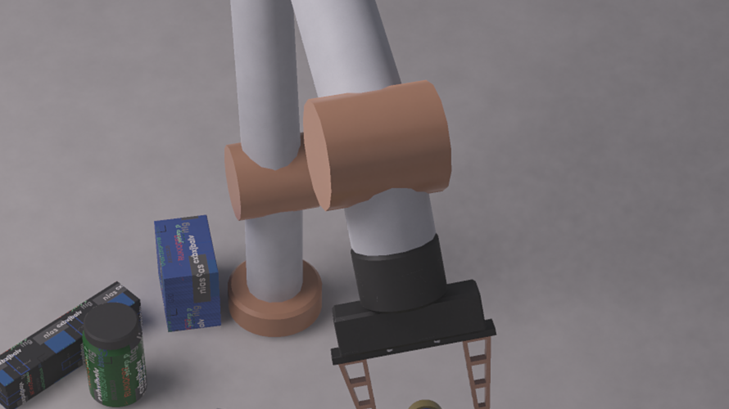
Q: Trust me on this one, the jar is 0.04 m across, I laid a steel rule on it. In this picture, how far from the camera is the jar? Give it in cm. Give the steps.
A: Physical span ~ 4.0 cm (your figure)
Opposite edges: (85, 357), (144, 351)
Span in the image = sqrt((144 - 85)**2 + (357 - 351)**2) = 59 px
Focal length ~ 1740 px
Depth = focal length * physical span / span in the image = 1740 * 4.0 / 59 = 118.0 cm
